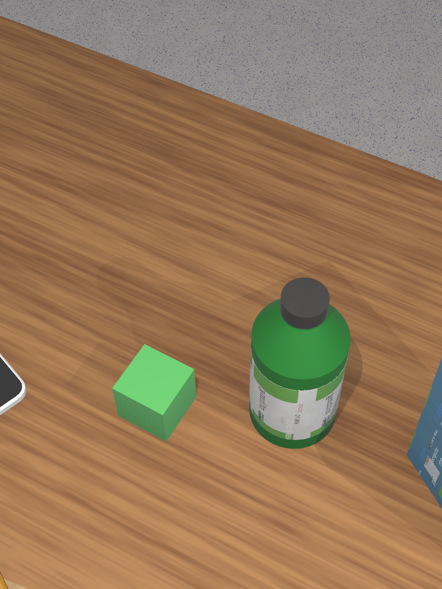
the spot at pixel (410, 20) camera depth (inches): 91
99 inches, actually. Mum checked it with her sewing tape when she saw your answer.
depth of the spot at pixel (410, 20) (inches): 99
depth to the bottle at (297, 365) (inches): 25
